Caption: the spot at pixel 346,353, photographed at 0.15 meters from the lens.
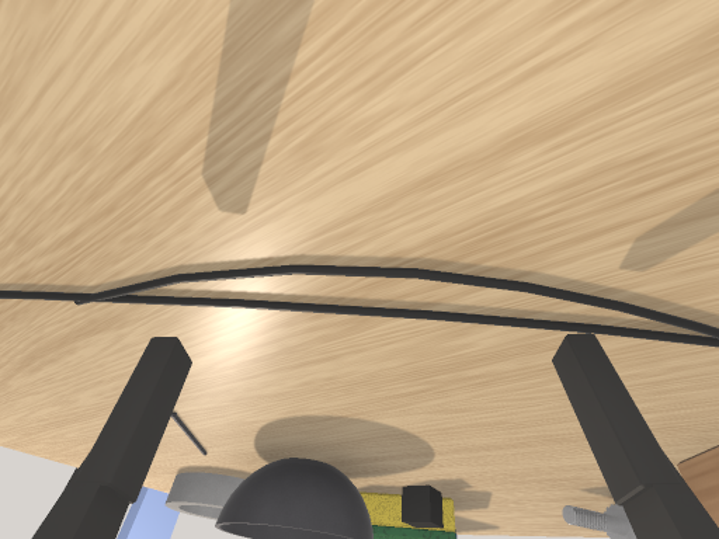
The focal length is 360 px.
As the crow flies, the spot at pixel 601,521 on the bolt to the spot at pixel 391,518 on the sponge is 0.16 meters.
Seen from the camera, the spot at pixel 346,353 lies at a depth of 0.15 meters.
